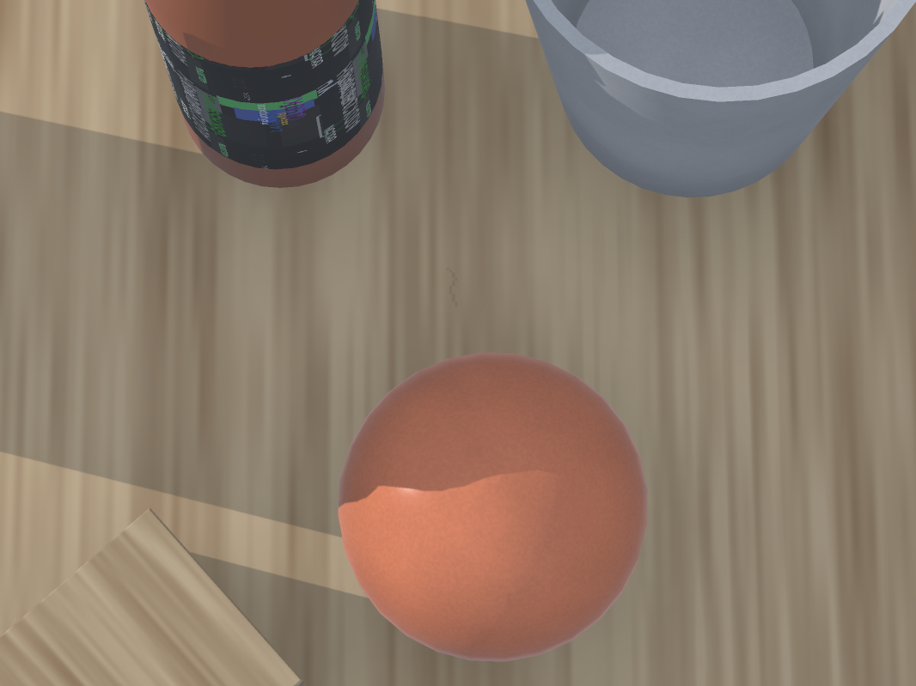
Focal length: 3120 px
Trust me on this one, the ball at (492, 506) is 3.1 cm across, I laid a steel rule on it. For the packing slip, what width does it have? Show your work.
True size = 3.1 cm (your figure)
There's nothing to calculate: the width is 3.1 cm.
